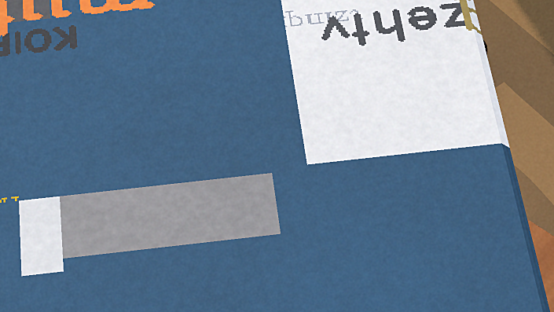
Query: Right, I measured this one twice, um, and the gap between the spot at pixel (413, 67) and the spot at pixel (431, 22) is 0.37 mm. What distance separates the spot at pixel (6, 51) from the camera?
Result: 175 mm
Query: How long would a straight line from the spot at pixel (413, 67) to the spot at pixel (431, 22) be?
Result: It looks closer to 6 mm, so I'd double-check that 0.37 mm.
